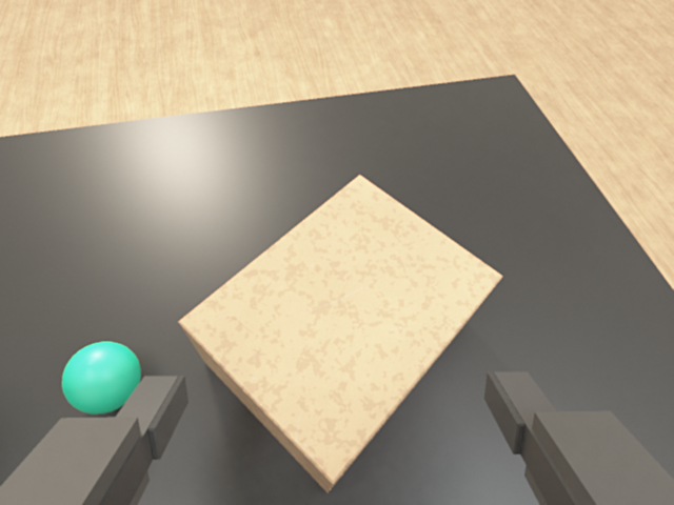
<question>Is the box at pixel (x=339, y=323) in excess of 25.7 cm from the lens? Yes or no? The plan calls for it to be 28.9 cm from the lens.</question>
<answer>no</answer>
